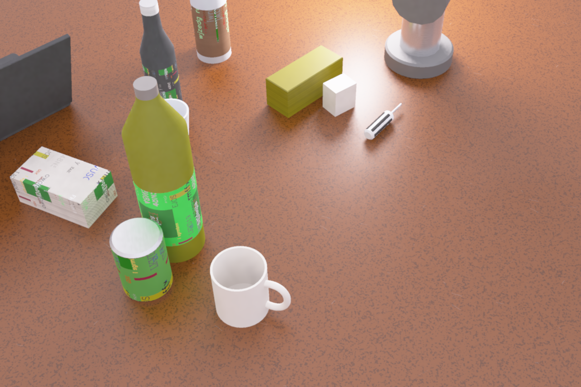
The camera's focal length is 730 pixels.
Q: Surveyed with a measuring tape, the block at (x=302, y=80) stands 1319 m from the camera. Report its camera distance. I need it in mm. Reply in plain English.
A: I think there's been a mix-up: it looks like 1319 millimeters, not 1319 m.
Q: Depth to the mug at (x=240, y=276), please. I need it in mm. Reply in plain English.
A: Roughly 1068 millimeters.
